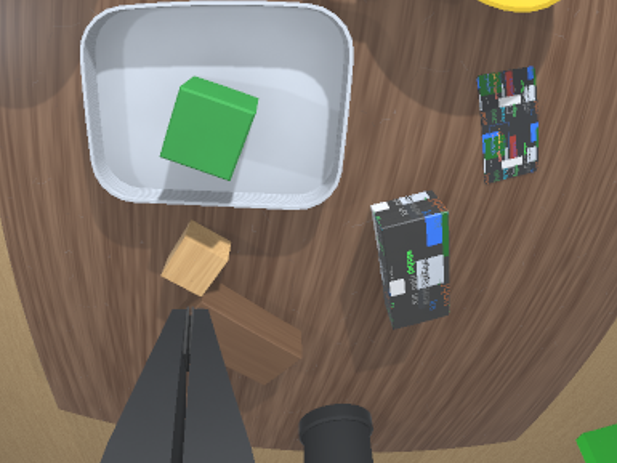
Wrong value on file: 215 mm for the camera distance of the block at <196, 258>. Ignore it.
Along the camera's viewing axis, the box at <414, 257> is 277 mm out.
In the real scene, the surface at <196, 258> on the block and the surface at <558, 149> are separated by 307 mm, point to point.
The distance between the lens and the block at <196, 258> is 274 mm.
